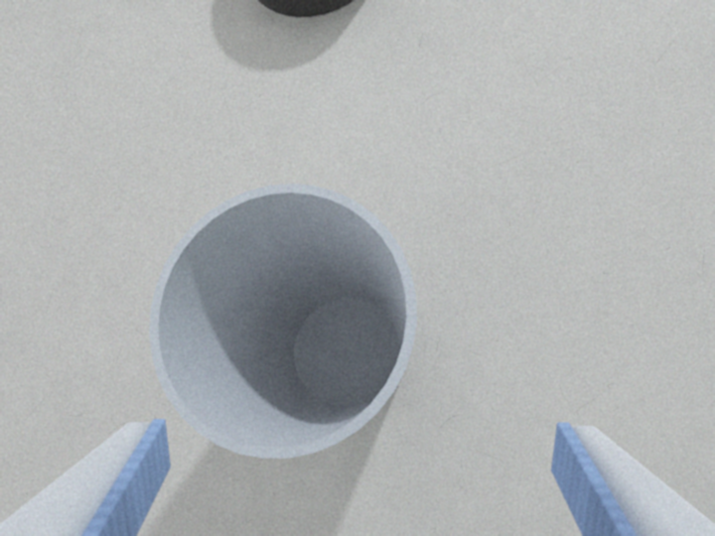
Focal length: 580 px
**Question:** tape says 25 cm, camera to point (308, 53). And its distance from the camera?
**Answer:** 25 cm

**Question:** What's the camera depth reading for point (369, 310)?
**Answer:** About 21 cm

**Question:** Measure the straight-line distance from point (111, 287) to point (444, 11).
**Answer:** About 18 cm

